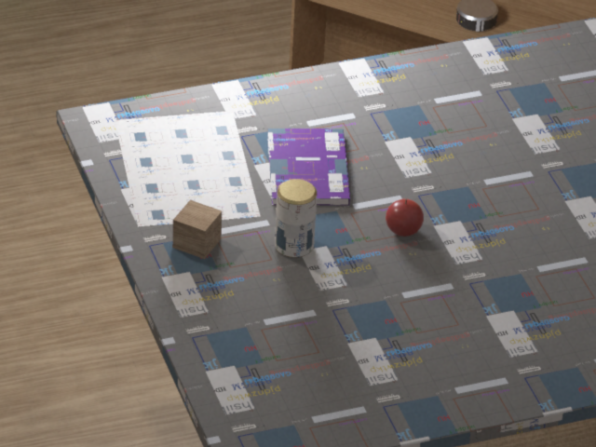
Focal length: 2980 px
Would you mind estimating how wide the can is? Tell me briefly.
Somewhere near 0.06 meters.
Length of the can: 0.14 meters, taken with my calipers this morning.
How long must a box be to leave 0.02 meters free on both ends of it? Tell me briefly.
That comes to 0.18 meters.
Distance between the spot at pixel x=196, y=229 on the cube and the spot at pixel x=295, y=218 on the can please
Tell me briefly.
It comes to 0.17 meters.
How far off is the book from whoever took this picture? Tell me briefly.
The camera is 5.41 meters from the book.
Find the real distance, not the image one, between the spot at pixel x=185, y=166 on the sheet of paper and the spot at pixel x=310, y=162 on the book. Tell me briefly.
Straight line: 0.23 meters.
